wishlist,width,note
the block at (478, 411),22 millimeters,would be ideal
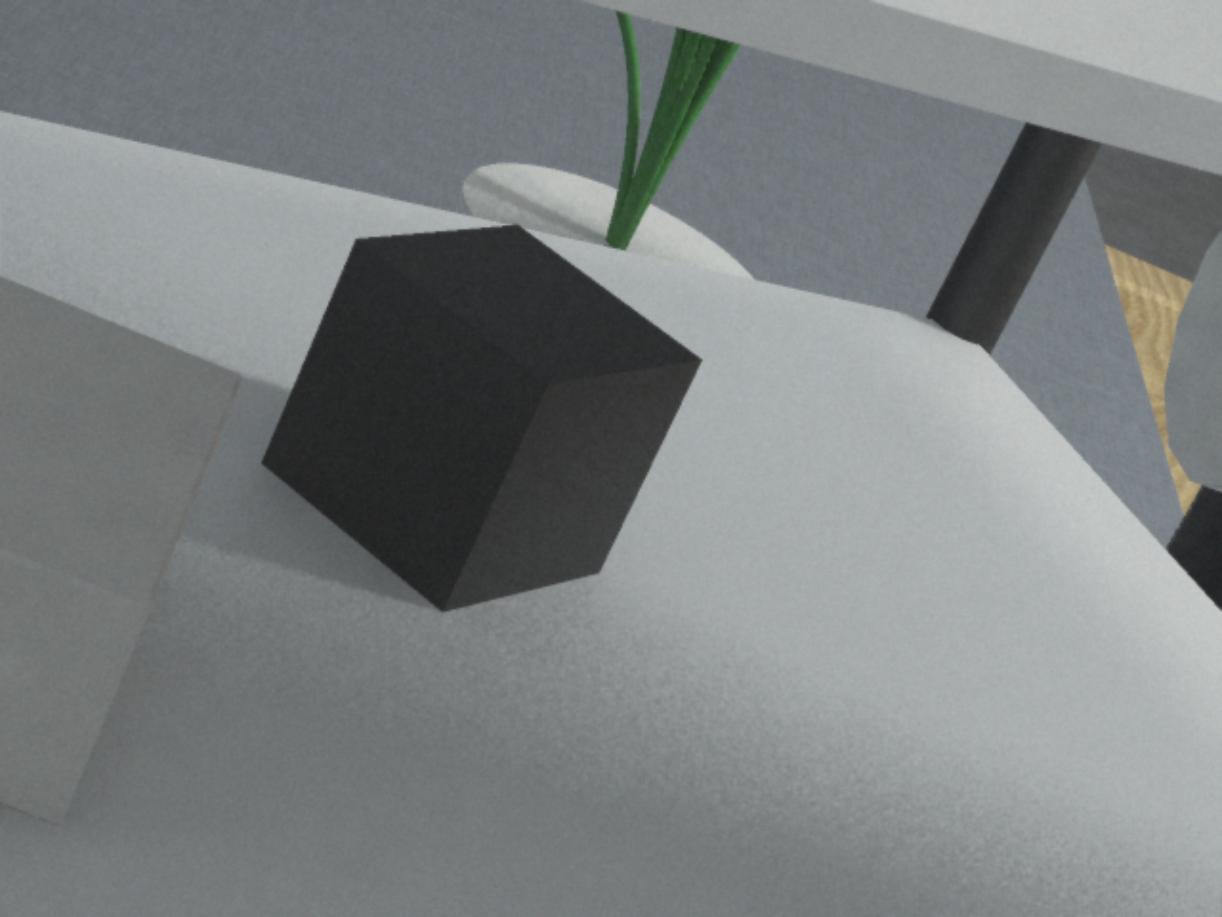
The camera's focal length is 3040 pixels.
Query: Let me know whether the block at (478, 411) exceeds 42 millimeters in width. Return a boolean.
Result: true
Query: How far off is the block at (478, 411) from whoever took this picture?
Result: ~516 millimeters
